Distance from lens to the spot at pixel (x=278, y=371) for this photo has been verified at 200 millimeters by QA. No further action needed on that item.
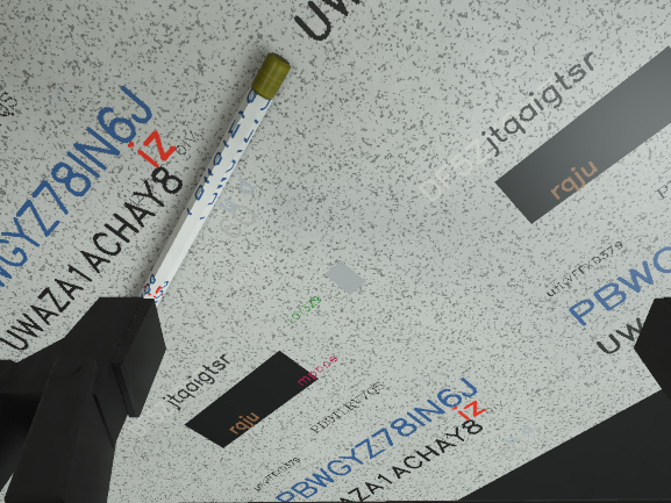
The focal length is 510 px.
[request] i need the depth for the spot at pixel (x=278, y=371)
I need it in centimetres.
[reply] 20cm
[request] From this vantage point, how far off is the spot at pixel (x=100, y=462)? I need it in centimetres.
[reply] 7.3cm
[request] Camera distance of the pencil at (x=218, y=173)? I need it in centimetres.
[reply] 15cm
